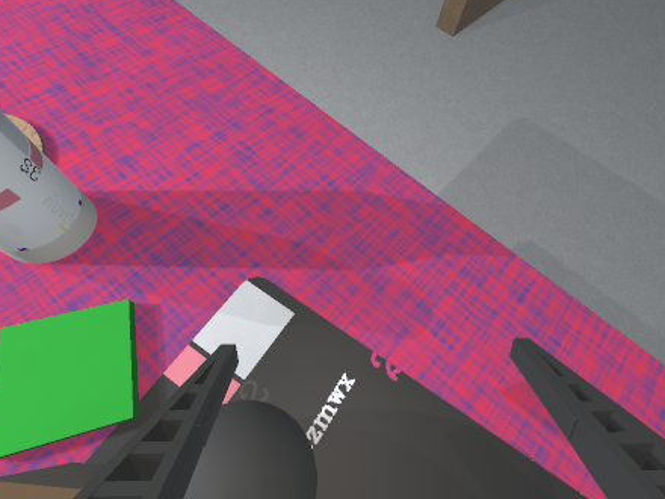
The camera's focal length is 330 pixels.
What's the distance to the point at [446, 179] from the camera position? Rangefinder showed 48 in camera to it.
48 in

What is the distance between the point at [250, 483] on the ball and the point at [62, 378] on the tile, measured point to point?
4 in

